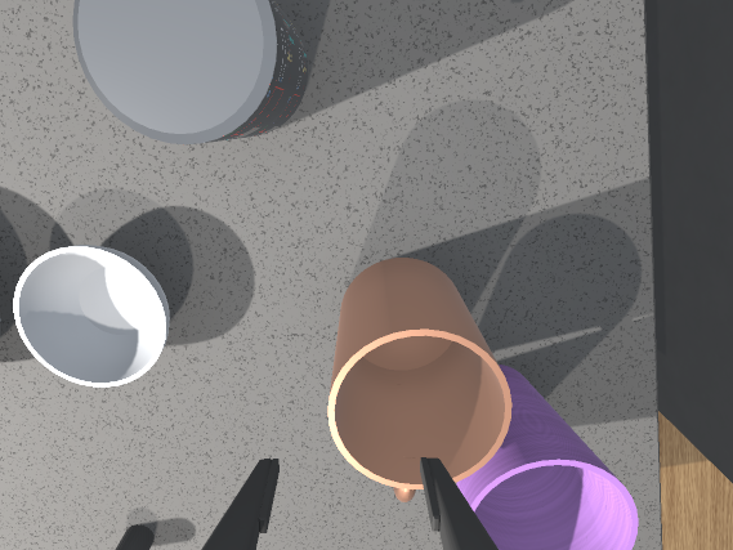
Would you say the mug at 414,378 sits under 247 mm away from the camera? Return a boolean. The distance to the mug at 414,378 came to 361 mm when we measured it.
False

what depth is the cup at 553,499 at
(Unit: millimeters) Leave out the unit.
326

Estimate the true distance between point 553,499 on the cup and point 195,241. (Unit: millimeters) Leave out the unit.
300

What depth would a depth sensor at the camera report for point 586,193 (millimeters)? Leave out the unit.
339

